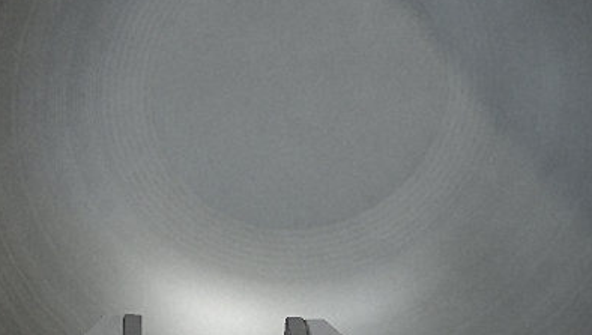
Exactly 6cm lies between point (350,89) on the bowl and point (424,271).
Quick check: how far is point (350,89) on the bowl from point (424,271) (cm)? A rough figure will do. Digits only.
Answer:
6
